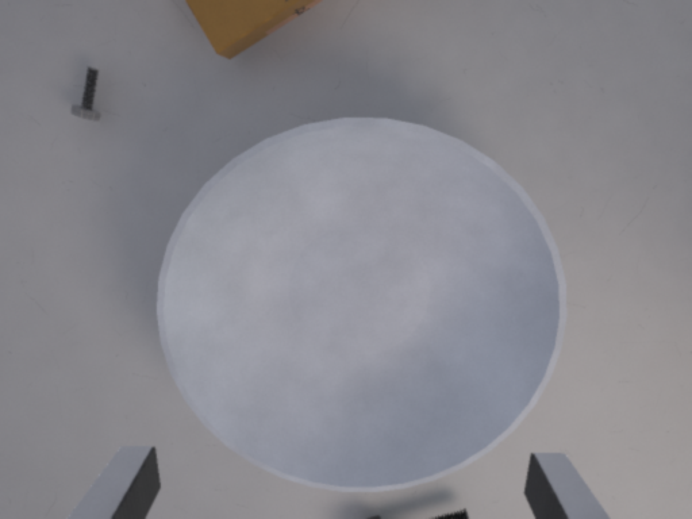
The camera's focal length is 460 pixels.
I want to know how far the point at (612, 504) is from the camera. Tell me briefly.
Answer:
286 mm or so.
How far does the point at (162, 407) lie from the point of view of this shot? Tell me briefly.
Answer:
Close to 269 mm.
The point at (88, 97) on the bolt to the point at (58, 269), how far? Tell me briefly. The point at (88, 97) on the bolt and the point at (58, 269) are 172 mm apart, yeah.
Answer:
The answer is 172 mm.
